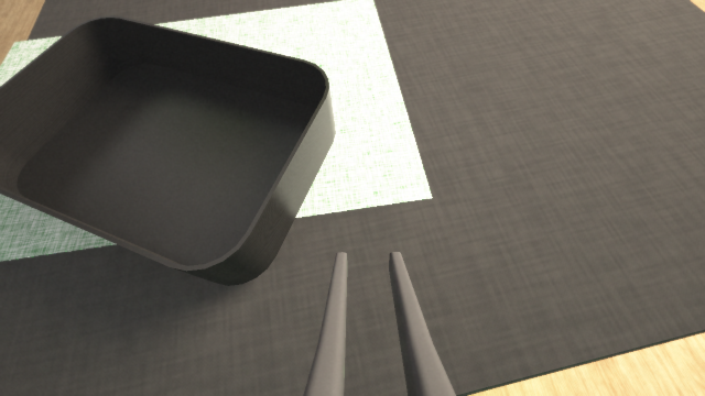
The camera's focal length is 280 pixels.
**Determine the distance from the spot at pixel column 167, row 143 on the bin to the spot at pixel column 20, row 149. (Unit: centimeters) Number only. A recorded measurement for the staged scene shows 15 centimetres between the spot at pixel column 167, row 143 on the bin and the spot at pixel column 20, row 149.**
15

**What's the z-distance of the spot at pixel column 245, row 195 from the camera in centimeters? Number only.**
28

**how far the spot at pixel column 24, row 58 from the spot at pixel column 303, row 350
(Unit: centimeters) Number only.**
54.9

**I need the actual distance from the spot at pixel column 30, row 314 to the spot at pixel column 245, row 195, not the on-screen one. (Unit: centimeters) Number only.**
20.2

